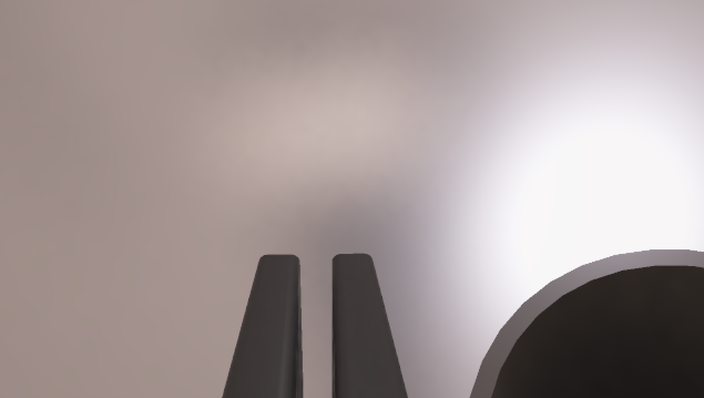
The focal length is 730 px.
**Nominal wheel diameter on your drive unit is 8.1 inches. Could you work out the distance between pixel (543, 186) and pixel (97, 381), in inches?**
6 inches

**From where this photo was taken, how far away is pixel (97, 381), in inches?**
8.6 inches

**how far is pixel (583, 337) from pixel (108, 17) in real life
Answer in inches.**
9.6 inches

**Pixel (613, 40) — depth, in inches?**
10.7 inches

